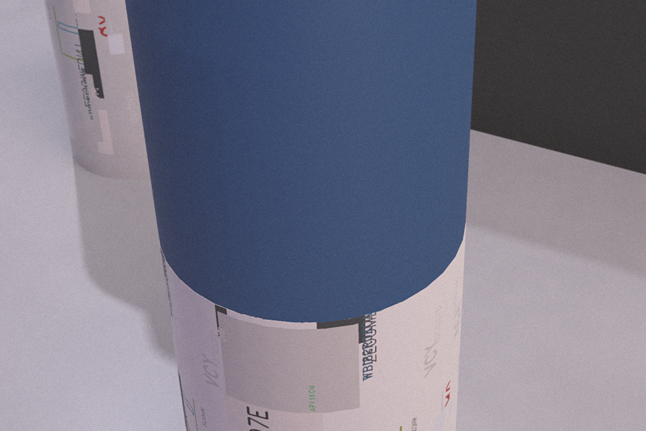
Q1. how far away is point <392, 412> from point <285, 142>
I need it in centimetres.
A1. 10.2

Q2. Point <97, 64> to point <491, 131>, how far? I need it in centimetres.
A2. 20.5

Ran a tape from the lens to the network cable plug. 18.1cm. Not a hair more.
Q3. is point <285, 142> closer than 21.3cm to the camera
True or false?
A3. False.

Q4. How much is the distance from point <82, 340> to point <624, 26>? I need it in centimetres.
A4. 28.5

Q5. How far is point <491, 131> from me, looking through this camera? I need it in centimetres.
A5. 66.4

